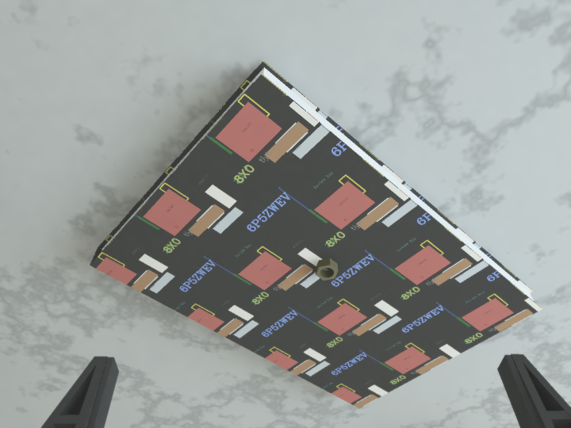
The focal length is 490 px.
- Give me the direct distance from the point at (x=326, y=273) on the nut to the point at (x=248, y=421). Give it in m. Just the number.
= 0.176
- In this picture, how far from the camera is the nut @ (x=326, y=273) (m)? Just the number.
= 0.243
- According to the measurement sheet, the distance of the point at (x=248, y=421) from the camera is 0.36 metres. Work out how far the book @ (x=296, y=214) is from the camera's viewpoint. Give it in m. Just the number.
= 0.222
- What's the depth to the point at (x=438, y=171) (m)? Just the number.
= 0.224
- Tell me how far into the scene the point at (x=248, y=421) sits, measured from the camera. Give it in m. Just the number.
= 0.36
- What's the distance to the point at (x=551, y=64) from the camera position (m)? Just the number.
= 0.193
